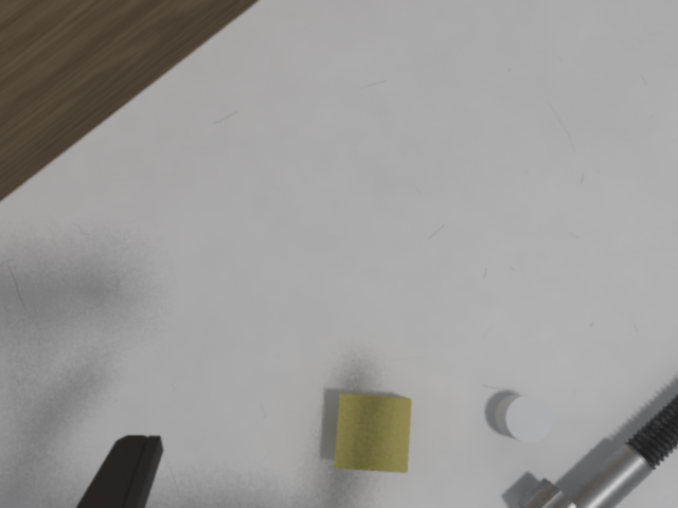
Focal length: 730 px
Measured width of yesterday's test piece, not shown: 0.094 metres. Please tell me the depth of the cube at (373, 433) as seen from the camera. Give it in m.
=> 0.372 metres.
